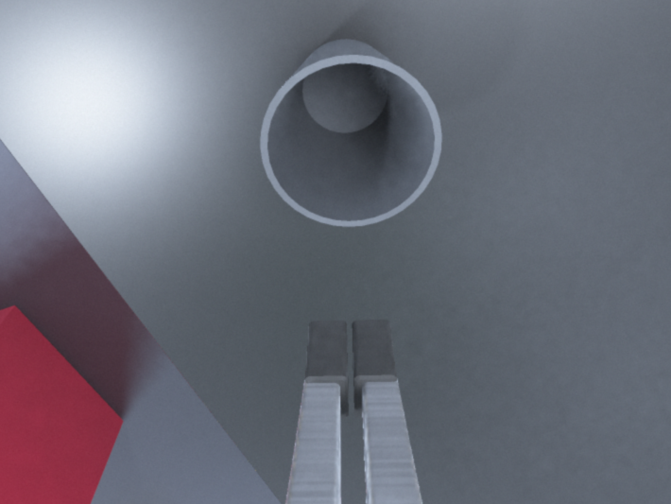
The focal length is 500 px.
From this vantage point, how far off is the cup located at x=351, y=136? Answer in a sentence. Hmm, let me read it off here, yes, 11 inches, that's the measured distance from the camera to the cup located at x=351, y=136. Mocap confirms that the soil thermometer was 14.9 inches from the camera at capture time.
That's 11 inches.

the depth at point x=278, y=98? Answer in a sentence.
The camera is 7.6 inches from point x=278, y=98.

